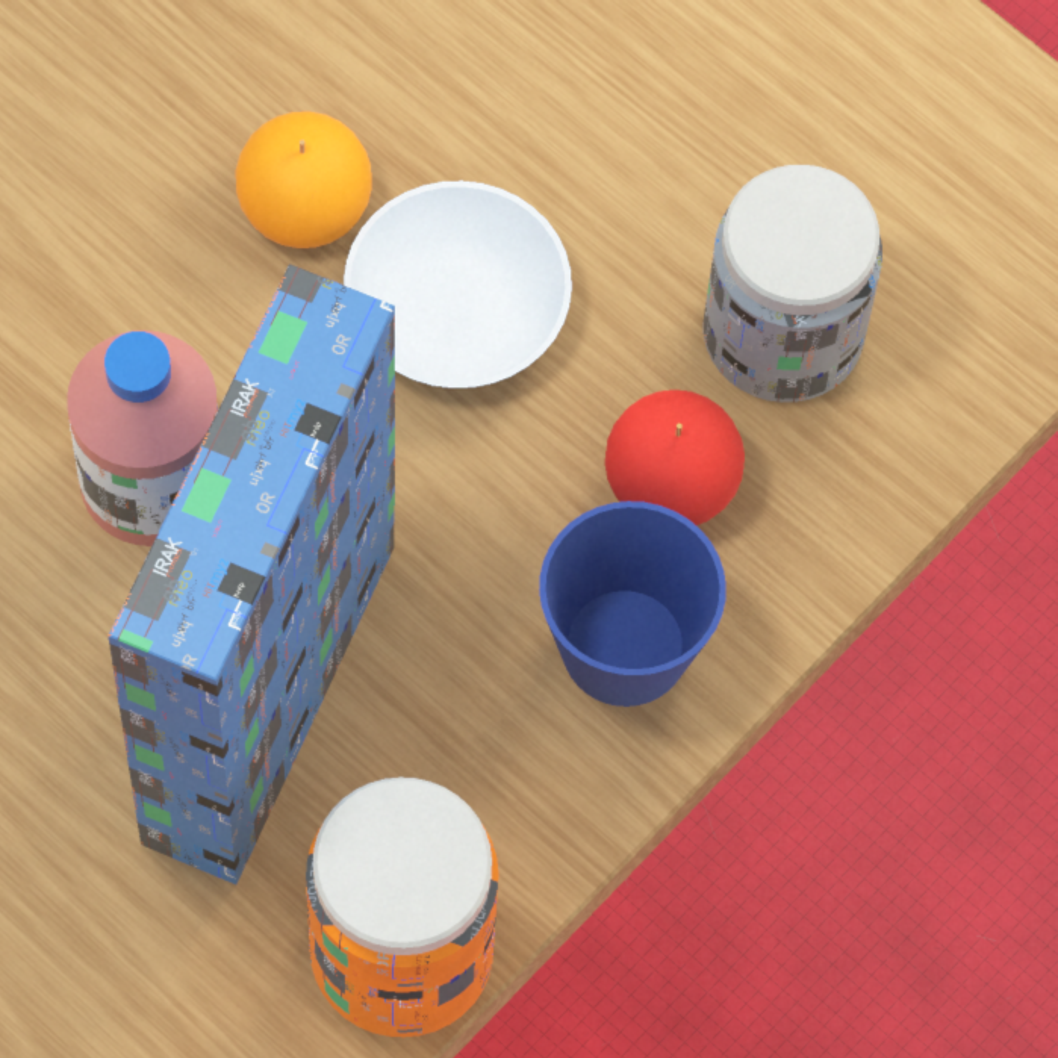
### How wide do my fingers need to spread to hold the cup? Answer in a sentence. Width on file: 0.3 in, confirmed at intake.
I think there's been a mix-up: it looks like 0.3 feet, not 0.3 in.

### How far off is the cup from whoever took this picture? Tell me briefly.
Estimated at 7.4 feet.

